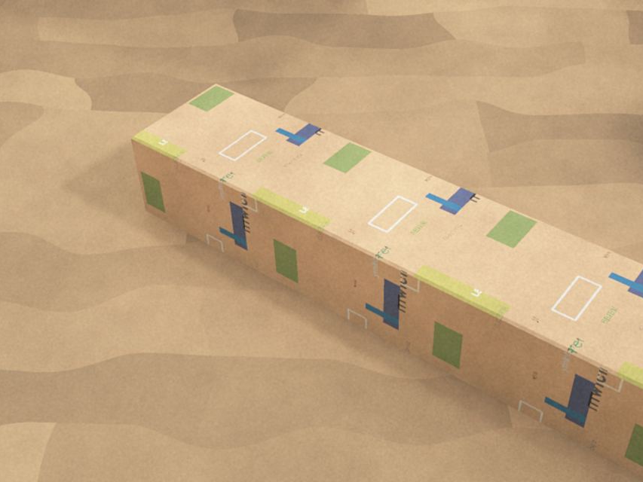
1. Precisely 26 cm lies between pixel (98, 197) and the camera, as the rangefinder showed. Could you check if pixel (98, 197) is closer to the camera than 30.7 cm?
yep
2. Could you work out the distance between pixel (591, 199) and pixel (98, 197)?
approximately 14 cm
